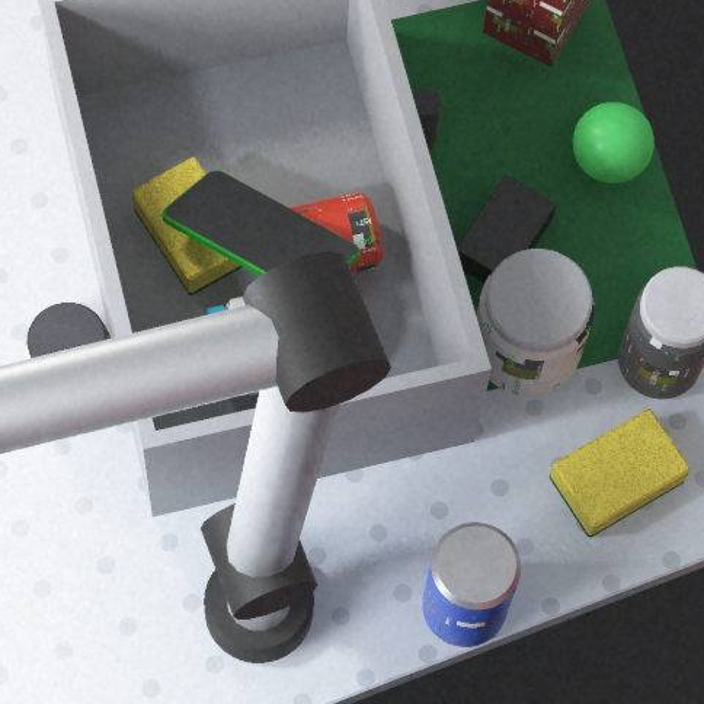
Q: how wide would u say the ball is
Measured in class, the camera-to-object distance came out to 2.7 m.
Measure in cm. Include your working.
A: Depth = 270.0 cm (from the question)
Endpoints: (573, 142), (653, 142)
Size in the image = 653 - 573 = 80 px
Focal length ≈ 2560 px
True size = depth × size in the image / focal length = 270.0 × 80 / 2560 = 8.4 cm
